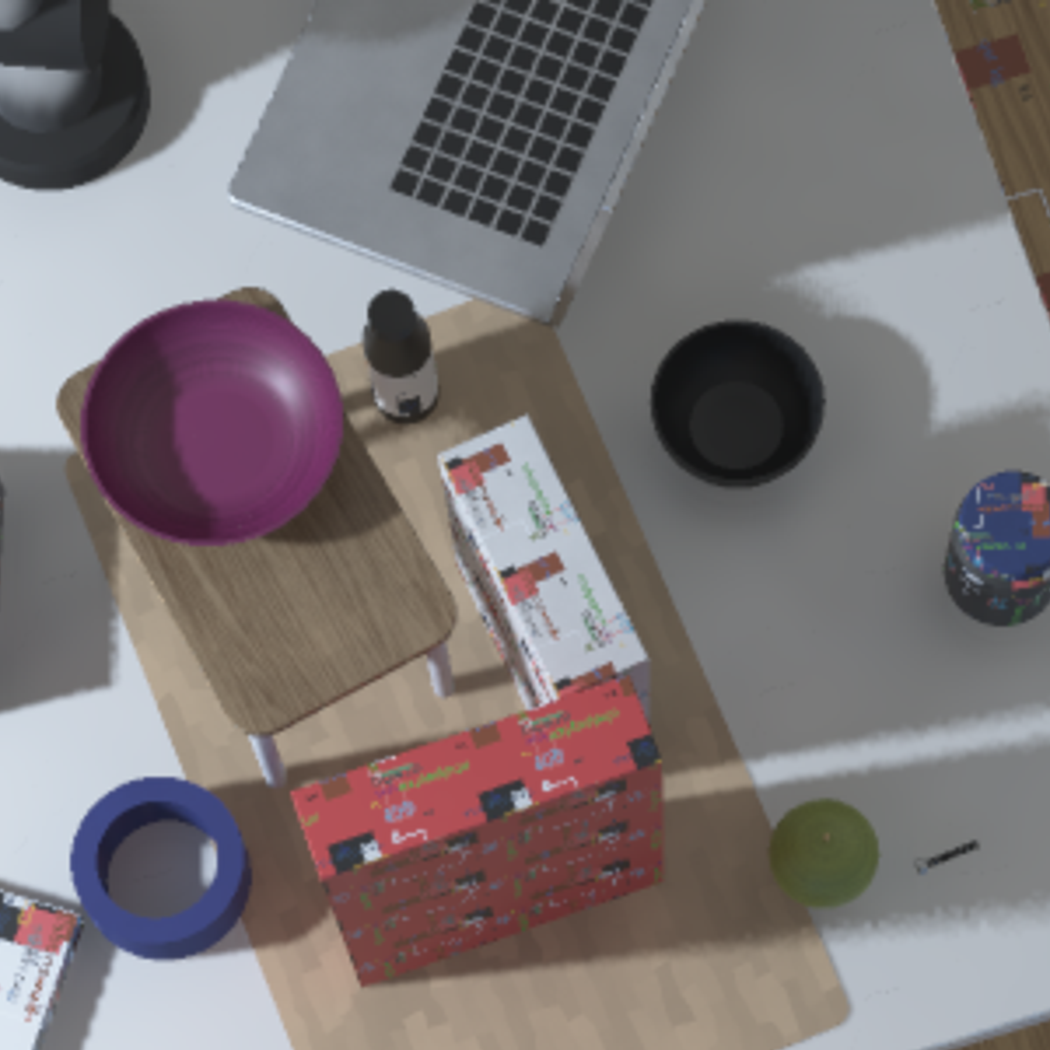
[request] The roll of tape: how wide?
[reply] 0.11 m
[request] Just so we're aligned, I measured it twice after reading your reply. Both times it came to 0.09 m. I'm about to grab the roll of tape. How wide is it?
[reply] 0.09 m
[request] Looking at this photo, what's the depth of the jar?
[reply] 1.86 m
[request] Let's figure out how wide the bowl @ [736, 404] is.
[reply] 0.09 m
